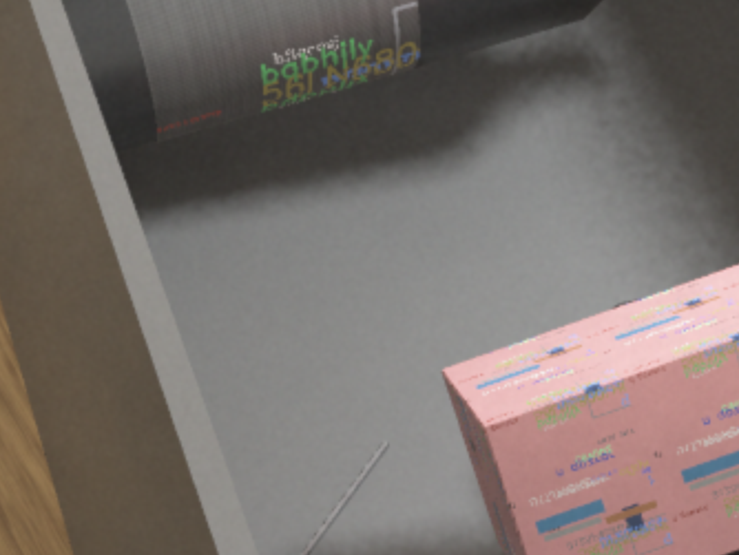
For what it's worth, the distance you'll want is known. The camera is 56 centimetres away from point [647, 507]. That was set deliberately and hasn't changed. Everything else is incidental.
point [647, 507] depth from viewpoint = 56 centimetres
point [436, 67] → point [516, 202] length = 7 centimetres
